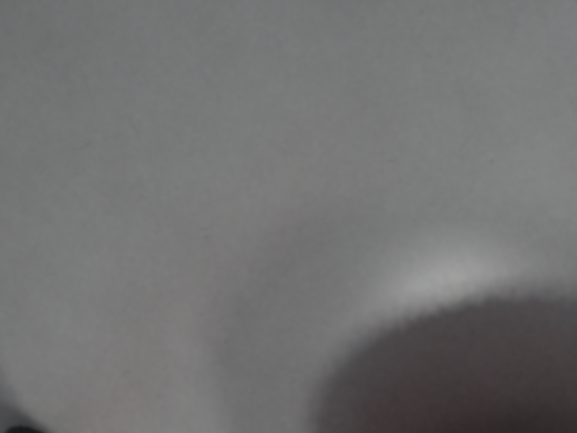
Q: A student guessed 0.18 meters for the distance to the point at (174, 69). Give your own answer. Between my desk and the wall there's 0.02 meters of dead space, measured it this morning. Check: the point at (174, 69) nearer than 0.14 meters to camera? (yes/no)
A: No
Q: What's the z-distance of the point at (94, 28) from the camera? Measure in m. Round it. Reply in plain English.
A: The depth of the point at (94, 28) is 0.21 meters.
